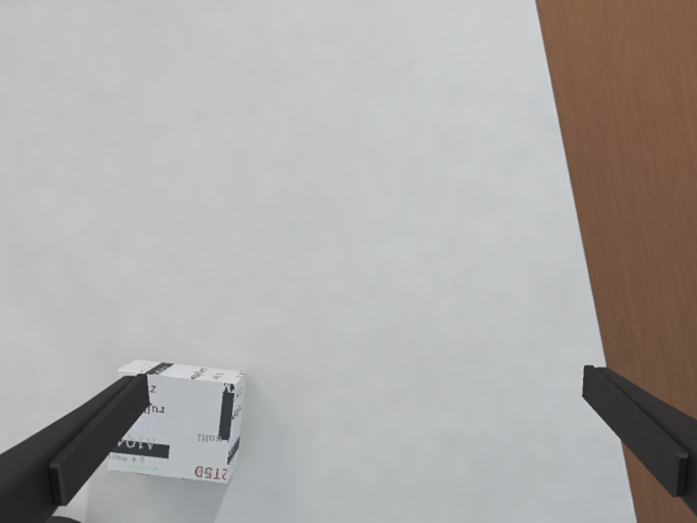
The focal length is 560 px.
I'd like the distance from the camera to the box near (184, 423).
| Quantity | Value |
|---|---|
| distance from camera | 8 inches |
8 inches
